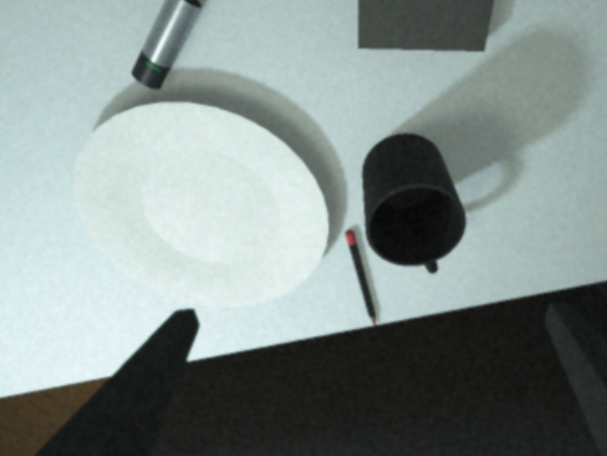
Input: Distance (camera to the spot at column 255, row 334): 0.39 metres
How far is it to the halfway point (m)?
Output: 0.195
